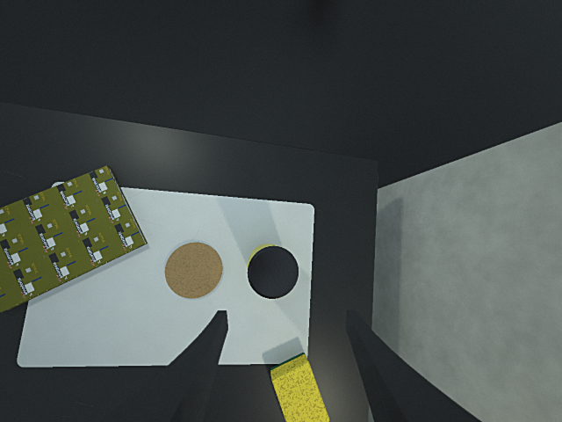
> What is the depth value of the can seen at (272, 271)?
30.6 centimeters.
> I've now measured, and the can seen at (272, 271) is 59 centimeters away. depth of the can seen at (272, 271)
59 centimeters.
